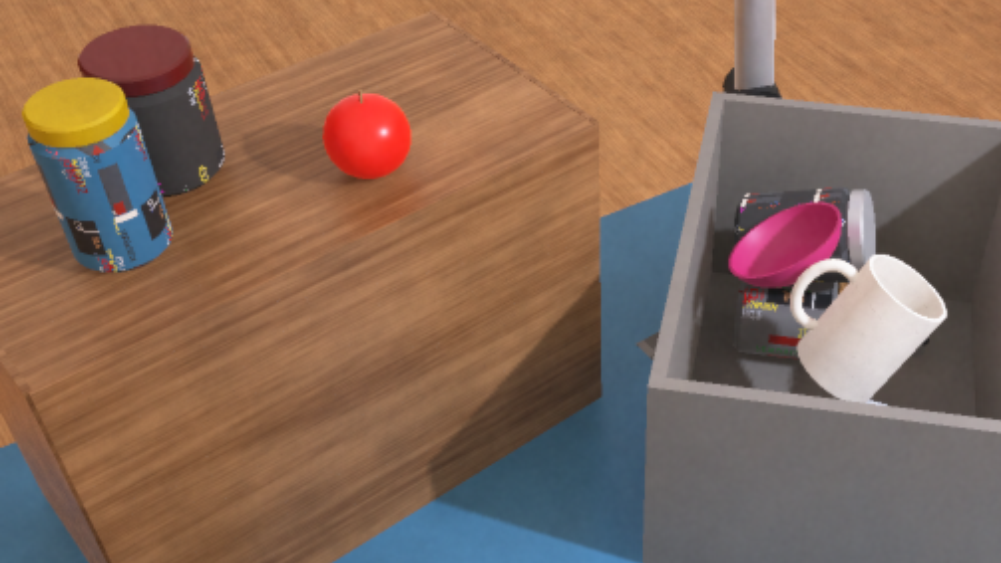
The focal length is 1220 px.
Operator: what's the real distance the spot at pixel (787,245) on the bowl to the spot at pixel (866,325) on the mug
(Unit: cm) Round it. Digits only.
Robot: 15
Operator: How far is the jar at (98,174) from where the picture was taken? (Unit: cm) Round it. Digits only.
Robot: 77
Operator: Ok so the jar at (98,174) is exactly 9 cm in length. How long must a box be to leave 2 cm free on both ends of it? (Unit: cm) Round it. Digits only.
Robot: 13
